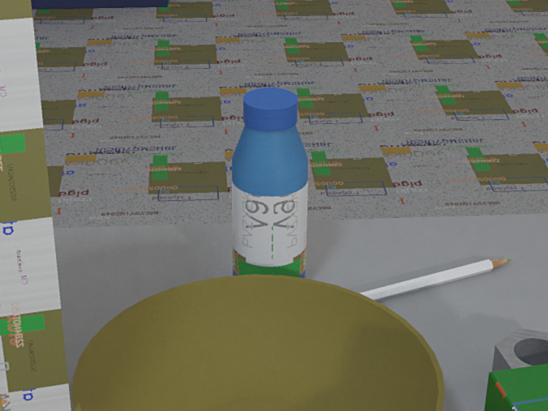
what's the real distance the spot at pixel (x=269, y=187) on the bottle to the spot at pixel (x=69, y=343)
14 cm
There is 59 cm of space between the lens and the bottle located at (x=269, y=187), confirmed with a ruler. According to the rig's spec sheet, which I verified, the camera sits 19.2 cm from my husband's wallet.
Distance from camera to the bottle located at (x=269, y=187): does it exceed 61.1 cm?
no
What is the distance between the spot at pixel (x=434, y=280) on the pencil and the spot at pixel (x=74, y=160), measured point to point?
179.4 cm
